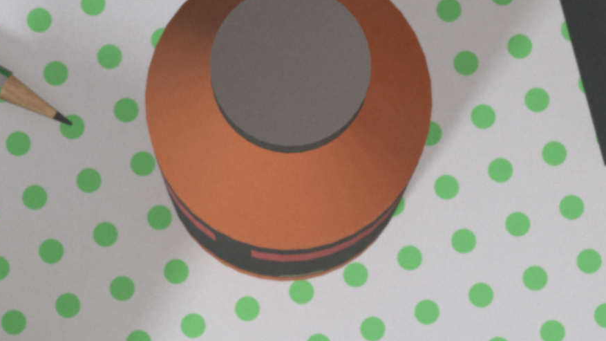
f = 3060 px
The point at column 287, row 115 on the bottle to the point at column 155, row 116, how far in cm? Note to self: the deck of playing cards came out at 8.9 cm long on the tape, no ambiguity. 5.4 cm
